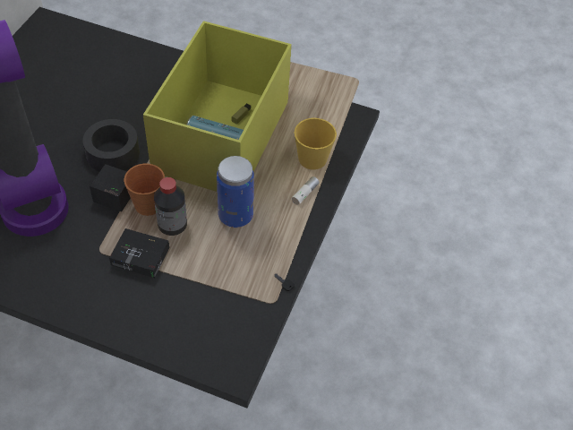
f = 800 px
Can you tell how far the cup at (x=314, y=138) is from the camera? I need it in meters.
1.71 meters
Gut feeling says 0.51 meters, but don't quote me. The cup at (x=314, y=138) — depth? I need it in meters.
1.71 meters
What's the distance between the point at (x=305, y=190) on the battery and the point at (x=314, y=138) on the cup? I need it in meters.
0.14 meters
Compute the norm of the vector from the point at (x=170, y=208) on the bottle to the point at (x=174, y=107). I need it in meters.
0.27 meters
